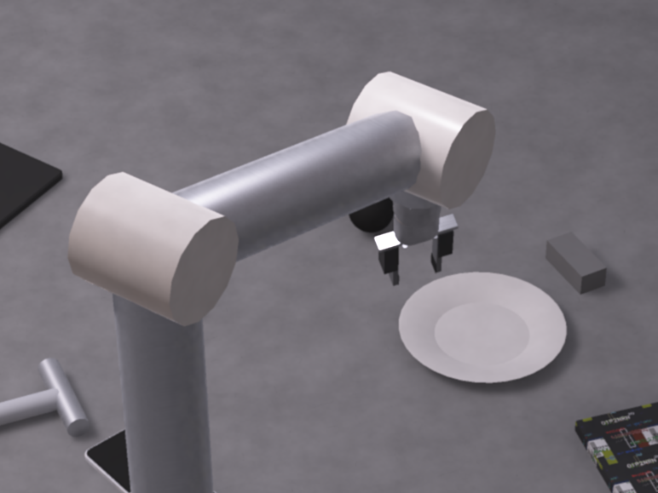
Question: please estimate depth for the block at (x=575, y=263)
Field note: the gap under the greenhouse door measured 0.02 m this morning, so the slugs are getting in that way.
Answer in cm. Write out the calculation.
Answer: True size ≈ 8.4 cm
Endpoints: (553, 238), (599, 287)
Size in pixels = √((599 − 553)² + (287 − 238)²) = 67 px
Focal length ≈ 2570 px
Distance from the camera = focal length × true size ÷ size in pixels = 2570 × 8.4 ÷ 67 = 322.2 cm
